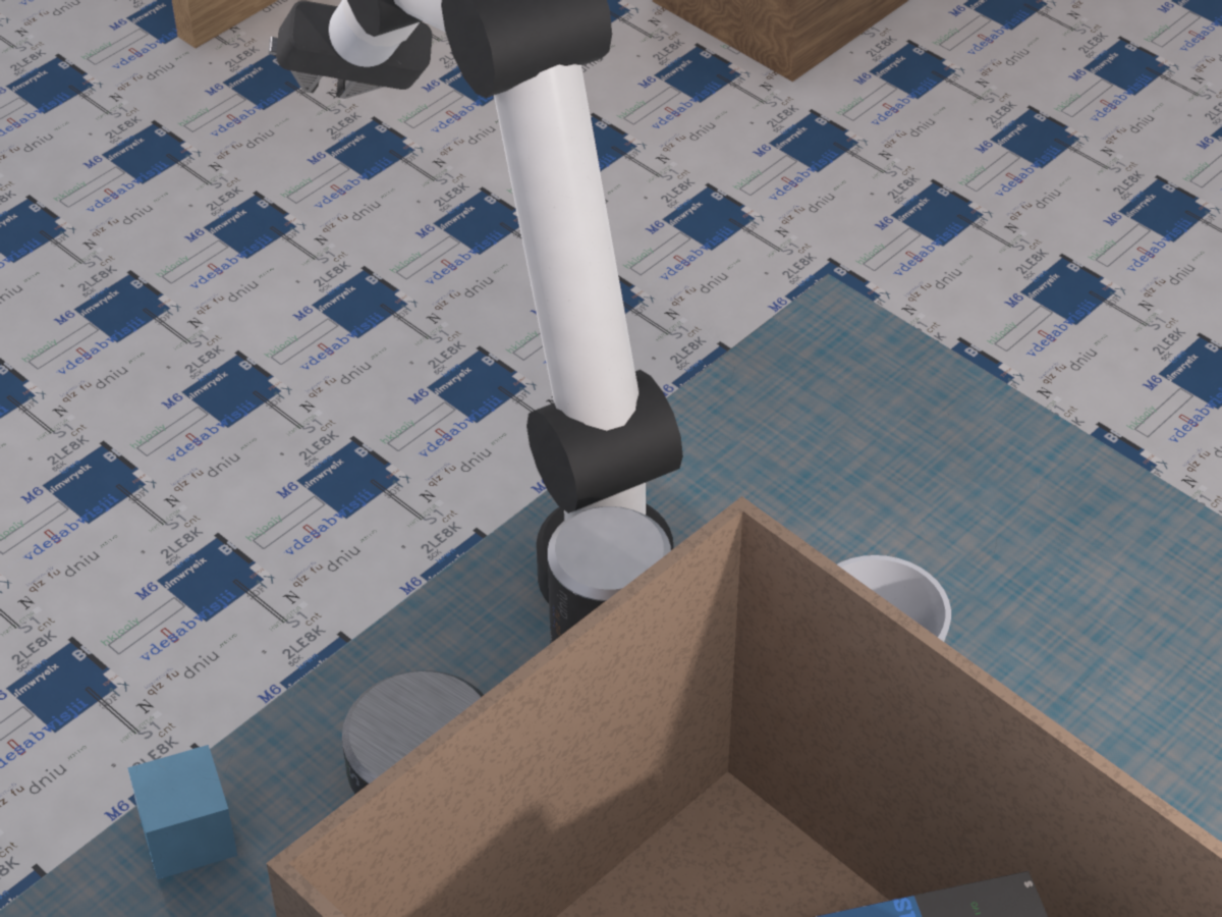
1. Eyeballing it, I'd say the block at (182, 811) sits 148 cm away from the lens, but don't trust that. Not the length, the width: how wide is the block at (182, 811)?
Approximately 4 cm.
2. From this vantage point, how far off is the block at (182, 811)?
Approximately 129 cm.
